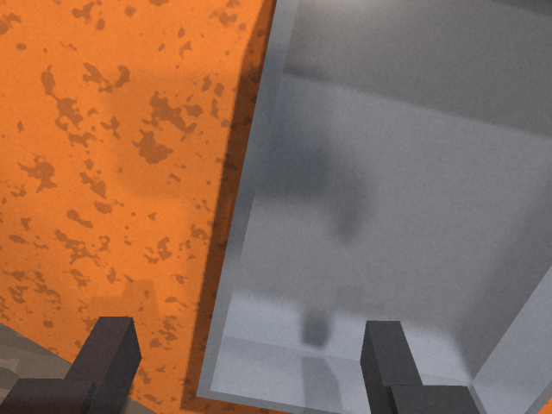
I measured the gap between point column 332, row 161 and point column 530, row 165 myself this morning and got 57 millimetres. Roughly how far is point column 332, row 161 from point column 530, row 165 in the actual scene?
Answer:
I get 57 millimetres.
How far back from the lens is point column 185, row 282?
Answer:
137 millimetres from the camera.
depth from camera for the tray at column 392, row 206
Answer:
It's 119 millimetres away.
